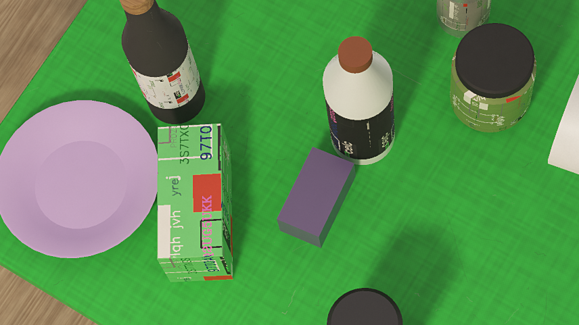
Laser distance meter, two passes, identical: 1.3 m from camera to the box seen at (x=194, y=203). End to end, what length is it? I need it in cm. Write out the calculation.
Distance from the camera ≈ 130.0 cm (as stated)
Edges: (193, 125), (195, 281)
Apparent span = √((195 − 193)² + (281 − 125)²) = 156 px
Focal length ≈ 1390 px
Actual span = distance from the camera × apparent span ÷ focal length = 130.0 × 156 ÷ 1390 = 14.6 cm
